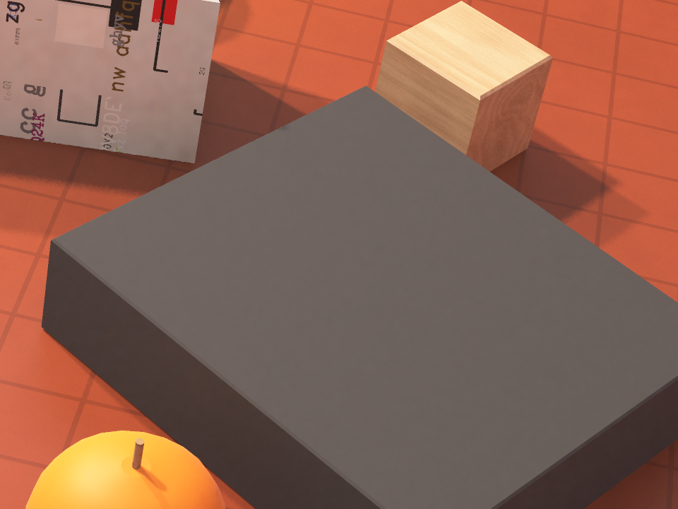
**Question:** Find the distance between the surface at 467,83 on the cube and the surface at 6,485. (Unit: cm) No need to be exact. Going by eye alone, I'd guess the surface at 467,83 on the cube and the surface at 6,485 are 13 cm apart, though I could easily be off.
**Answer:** 24 cm

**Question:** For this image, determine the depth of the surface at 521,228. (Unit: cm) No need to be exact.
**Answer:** 76 cm

